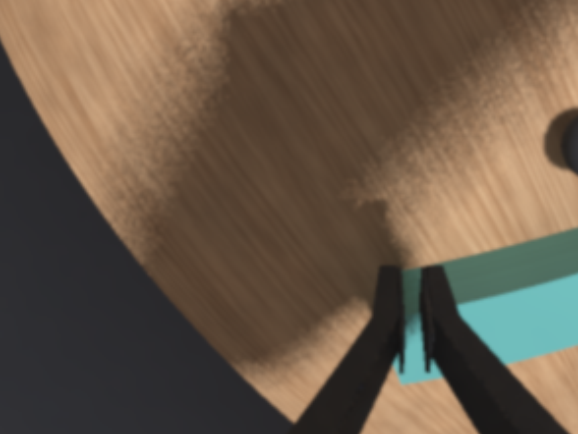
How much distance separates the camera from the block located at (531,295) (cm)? approximately 16.7 centimetres
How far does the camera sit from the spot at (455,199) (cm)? approximately 19.1 centimetres
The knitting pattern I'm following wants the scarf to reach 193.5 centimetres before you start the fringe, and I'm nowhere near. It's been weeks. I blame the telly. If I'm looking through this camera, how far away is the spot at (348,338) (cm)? approximately 24.7 centimetres
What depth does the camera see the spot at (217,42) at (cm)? approximately 18.2 centimetres
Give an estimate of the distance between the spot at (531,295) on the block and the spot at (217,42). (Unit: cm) approximately 17.7 centimetres
